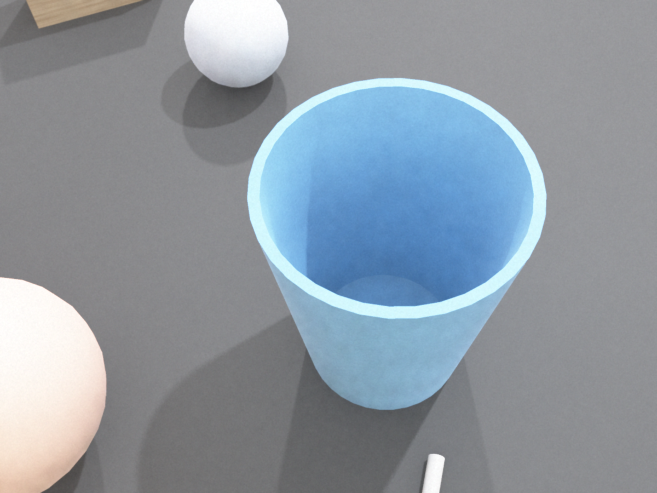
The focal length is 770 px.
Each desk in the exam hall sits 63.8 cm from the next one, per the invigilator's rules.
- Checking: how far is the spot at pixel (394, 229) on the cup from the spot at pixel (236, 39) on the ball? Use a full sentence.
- The 3D distance between the spot at pixel (394, 229) on the cup and the spot at pixel (236, 39) on the ball comes to 10.4 cm.
